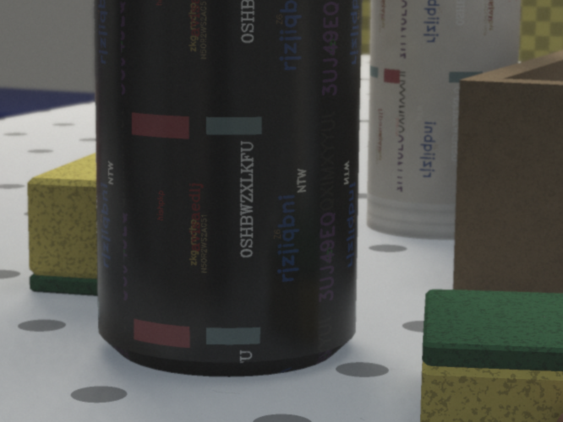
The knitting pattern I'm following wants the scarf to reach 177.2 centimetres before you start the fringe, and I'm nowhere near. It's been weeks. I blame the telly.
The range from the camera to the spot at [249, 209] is 41.8 centimetres.
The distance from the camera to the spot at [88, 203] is 52 centimetres.
